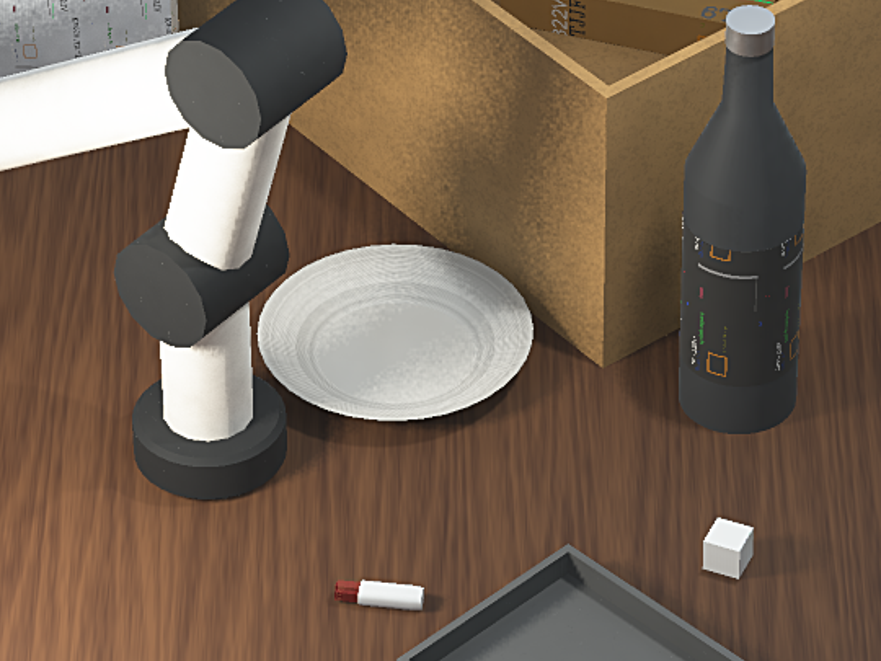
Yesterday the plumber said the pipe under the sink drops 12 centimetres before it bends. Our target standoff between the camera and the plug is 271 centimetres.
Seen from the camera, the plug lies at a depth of 331 centimetres.
